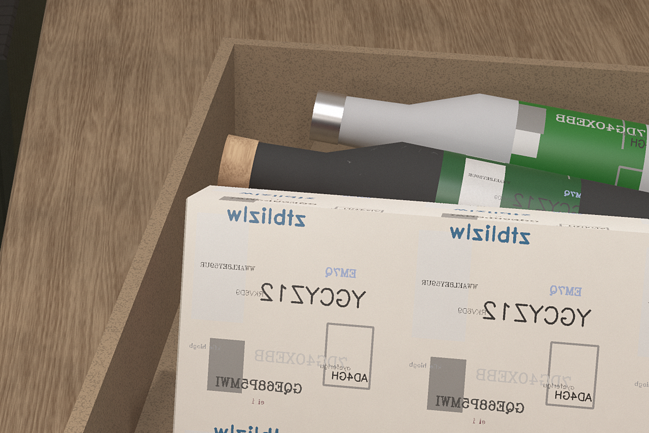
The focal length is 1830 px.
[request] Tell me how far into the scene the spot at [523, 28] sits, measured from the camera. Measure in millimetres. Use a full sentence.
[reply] Seen from the camera, the spot at [523, 28] lies at a depth of 1355 mm.
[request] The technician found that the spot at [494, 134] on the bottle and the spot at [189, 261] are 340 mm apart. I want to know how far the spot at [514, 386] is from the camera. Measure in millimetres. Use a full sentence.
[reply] In camera coordinates, the spot at [514, 386] has a depth of 773 mm.
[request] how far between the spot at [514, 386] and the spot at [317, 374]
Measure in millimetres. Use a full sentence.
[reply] A straight line from the spot at [514, 386] to the spot at [317, 374] would be 84 mm long.
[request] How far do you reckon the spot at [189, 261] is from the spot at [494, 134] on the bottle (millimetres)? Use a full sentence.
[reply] From the spot at [494, 134] on the bottle to the spot at [189, 261] it is 340 mm.
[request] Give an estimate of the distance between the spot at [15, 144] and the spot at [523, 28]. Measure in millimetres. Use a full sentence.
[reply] A straight line from the spot at [15, 144] to the spot at [523, 28] would be 854 mm long.
